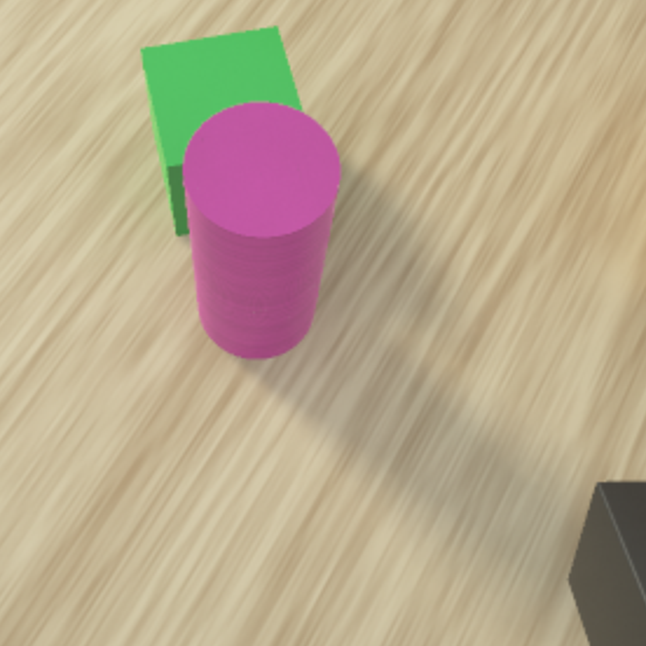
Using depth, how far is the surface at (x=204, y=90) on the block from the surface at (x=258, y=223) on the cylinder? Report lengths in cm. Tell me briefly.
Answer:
That's roughly 7.6 cm.
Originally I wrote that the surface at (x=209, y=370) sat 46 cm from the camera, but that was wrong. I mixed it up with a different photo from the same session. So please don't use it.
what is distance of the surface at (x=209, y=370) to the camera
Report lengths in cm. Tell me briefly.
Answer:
The depth is 27.1 cm.
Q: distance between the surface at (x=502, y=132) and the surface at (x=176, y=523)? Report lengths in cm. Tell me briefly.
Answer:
16.9 cm or so.
